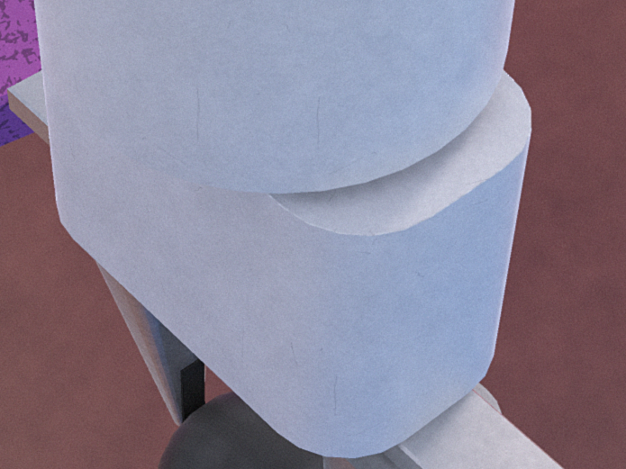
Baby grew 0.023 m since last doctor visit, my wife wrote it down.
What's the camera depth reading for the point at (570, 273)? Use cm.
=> 142.7
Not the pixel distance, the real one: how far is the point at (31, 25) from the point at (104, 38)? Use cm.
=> 37.3
